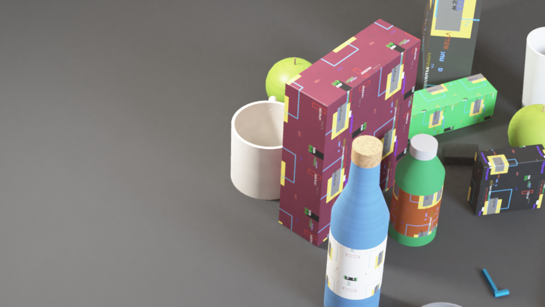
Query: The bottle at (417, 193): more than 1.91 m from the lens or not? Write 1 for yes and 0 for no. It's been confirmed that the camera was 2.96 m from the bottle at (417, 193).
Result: 1.
